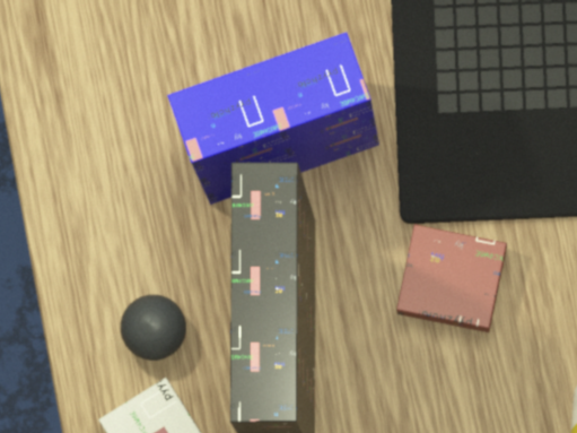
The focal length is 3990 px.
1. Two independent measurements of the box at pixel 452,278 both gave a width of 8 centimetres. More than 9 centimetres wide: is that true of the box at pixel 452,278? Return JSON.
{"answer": false}
